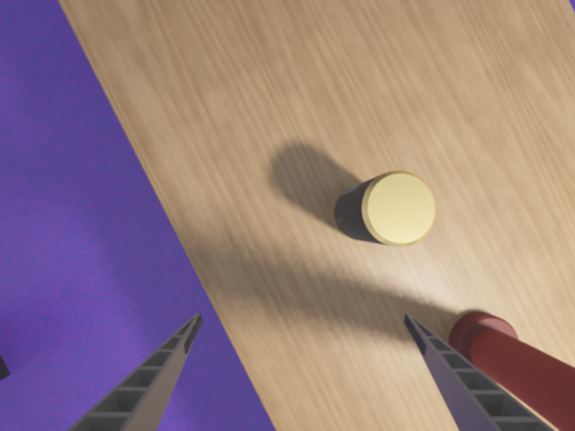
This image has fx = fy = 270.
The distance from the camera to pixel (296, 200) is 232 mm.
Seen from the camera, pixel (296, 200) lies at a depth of 232 mm.
